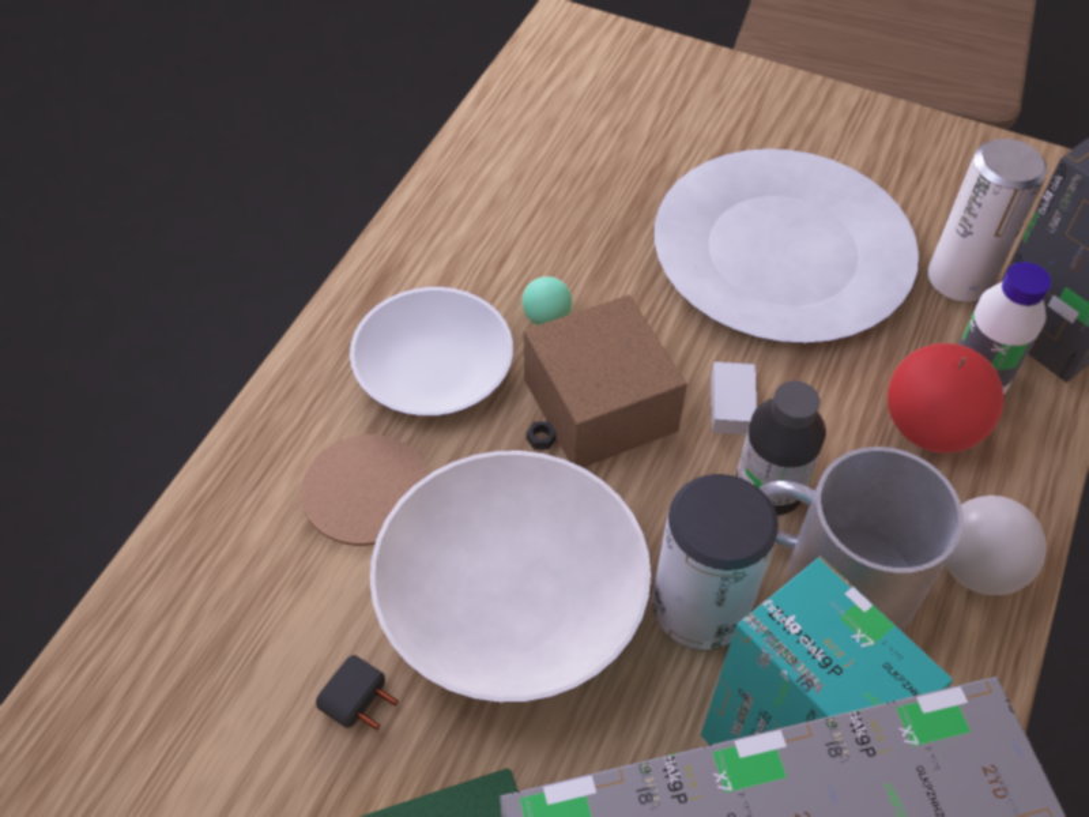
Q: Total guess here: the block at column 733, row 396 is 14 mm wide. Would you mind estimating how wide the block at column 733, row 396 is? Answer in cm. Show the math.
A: Distance ≈ 88.8 cm
Edges: (712, 398), (754, 398)
Apparent size = 754 − 712 = 42 px
Focal length ≈ 1180 px
True size = distance × apparent size / focal length = 88.8 × 42 / 1180 = 3.2 cm
